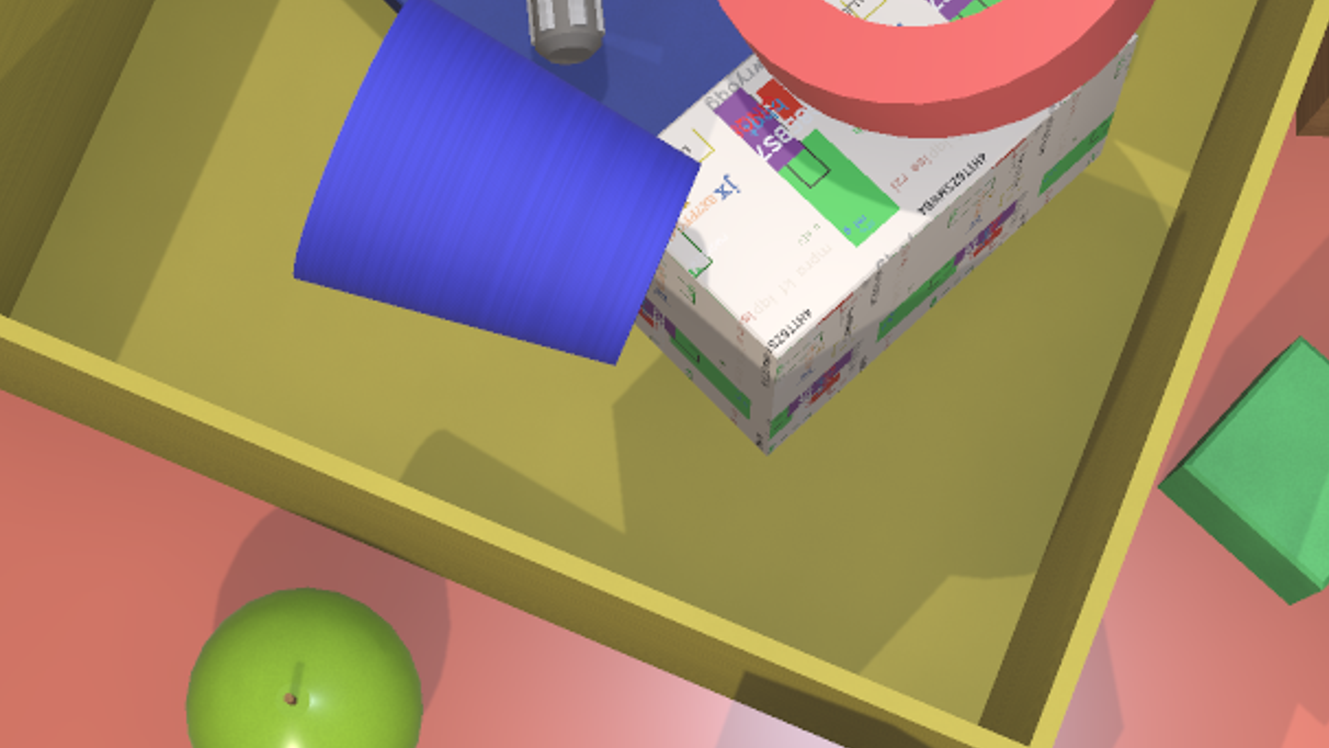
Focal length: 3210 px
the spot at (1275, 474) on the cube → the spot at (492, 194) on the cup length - 23.9 centimetres.
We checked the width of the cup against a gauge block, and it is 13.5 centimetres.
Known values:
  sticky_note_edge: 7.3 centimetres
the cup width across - 13.5 centimetres.
